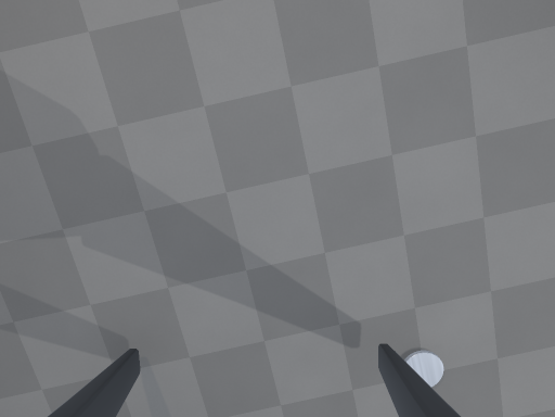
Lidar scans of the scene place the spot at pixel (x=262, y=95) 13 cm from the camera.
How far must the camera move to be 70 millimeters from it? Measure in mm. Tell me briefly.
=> Going by the figure you gave, it's 60 millimeters.
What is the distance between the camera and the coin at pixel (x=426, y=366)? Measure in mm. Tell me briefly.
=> Depth: 154 millimeters.
